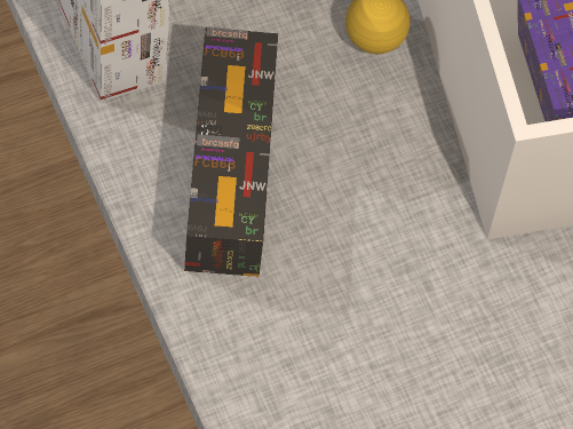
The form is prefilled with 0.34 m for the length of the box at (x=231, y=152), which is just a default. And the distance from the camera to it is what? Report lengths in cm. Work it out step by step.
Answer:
Physical span ≈ 20.8 cm
Endpoints: (221, 274), (242, 31)
Span in the image = √((242 − 221)² + (274 − 31)²) = 244 px
Focal length ≈ 2460 px
Depth = focal length × physical span / span in the image = 2460 × 20.8 / 244 = 209.7 cm
